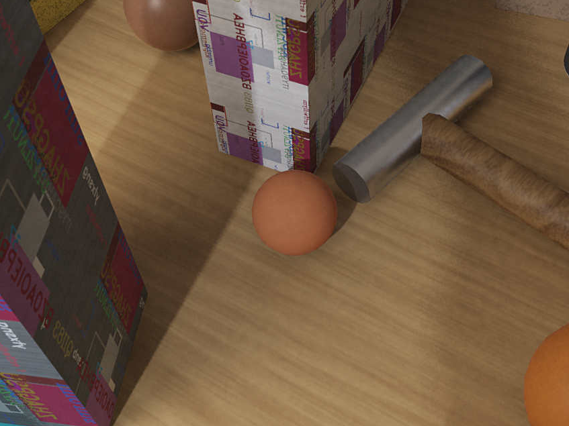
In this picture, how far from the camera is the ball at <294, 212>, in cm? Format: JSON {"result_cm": 33.7}
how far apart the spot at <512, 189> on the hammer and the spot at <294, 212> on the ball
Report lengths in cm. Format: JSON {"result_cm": 11.3}
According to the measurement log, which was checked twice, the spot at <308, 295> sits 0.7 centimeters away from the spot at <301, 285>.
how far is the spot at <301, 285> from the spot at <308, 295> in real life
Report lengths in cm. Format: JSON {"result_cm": 0.7}
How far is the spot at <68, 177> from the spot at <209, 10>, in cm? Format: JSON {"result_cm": 12.4}
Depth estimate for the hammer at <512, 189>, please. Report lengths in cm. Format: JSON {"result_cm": 39.1}
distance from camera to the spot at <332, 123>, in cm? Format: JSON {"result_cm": 43.3}
